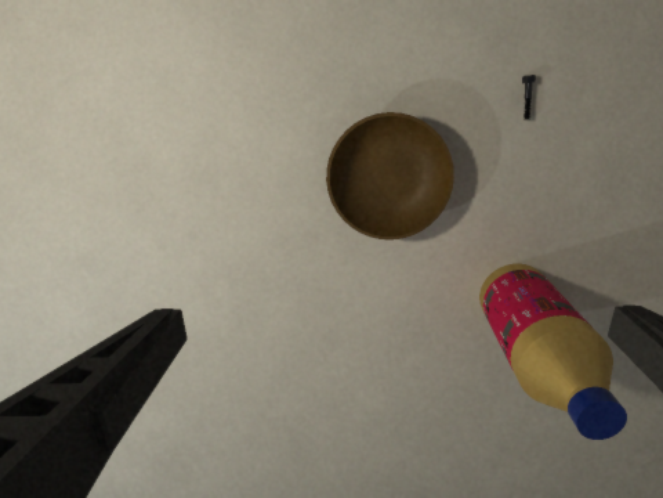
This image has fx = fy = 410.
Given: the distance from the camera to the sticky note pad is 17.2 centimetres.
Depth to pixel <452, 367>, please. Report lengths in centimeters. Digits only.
43.1
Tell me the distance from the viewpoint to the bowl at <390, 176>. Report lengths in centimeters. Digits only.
36.5
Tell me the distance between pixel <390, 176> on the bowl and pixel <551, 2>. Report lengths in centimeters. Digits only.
18.5
